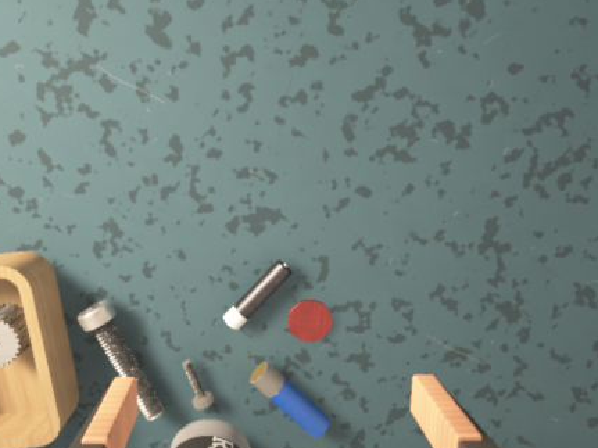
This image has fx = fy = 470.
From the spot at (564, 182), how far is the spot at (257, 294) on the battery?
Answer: 16.9 cm
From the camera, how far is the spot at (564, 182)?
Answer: 25.9 cm
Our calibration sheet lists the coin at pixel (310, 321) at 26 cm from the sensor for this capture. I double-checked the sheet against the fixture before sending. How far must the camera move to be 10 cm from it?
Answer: 16 cm
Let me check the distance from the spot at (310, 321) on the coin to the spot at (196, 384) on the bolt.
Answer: 7.3 cm
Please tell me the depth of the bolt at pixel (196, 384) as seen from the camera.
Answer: 25.5 cm
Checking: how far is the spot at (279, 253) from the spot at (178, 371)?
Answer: 9.1 cm
